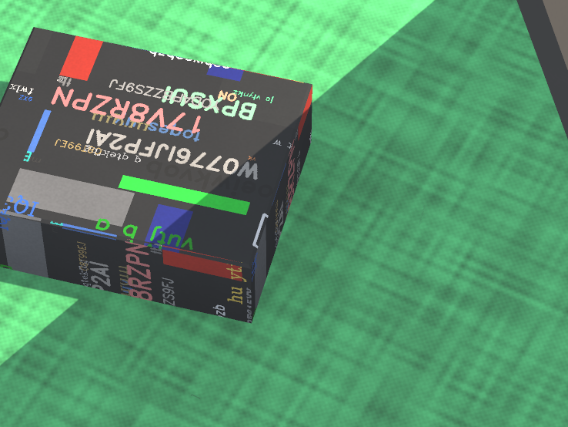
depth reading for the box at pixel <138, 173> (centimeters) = 62.3
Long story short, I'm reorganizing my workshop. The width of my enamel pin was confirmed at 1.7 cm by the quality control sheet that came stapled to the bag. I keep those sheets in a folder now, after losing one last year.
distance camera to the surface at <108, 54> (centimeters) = 64.8
